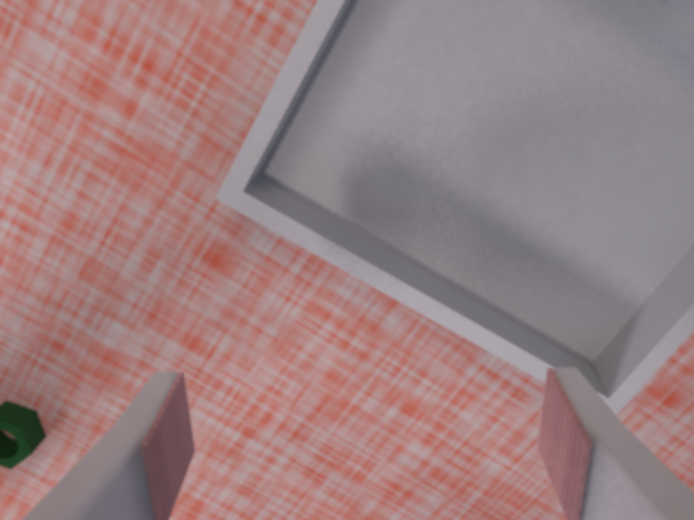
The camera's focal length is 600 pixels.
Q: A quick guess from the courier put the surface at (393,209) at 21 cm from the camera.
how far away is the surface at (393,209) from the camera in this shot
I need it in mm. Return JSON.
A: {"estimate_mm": 241}
